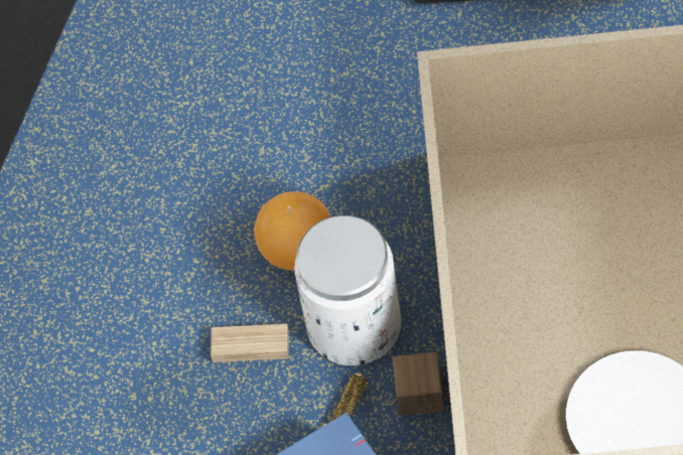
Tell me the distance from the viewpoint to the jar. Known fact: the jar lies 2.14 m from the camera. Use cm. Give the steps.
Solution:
Depth ~ 214.0 cm (your figure)
There's nothing to calculate: the depth is 214.0 cm.
